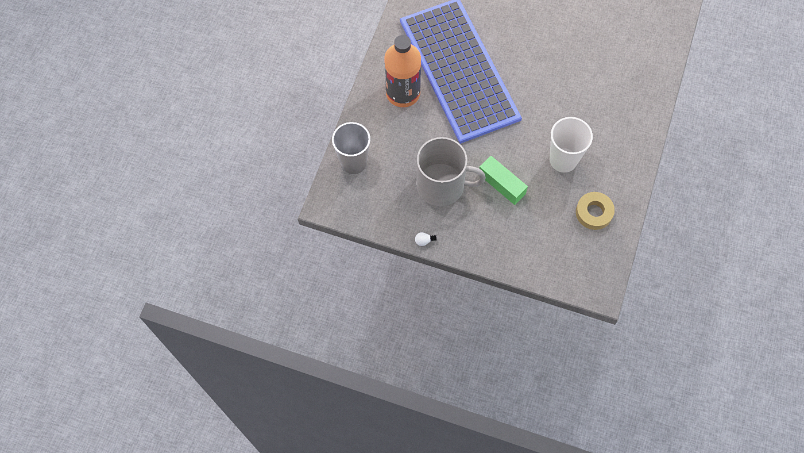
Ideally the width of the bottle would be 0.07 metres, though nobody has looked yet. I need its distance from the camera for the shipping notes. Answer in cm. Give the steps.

True span ≈ 6.6 cm
Edges: (385, 71), (420, 71)
Apparent span = 420 − 385 = 35 px
Focal length ≈ 960 px
Depth = focal length × true span ÷ apparent span = 960 × 6.6 ÷ 35 = 181.0 cm
